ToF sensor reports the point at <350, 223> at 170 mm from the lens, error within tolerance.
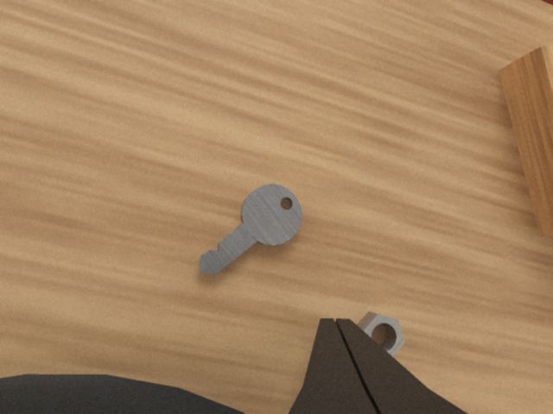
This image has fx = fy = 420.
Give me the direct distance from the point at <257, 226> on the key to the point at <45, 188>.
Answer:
I get 75 mm.
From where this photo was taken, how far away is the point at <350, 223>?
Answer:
That's 170 mm.
